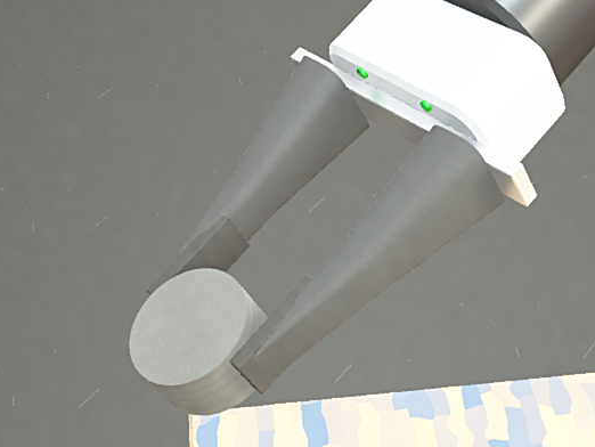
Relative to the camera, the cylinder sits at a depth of 42 centimeters.
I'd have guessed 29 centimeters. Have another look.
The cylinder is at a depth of 42 centimeters.
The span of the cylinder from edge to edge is 5 centimeters.
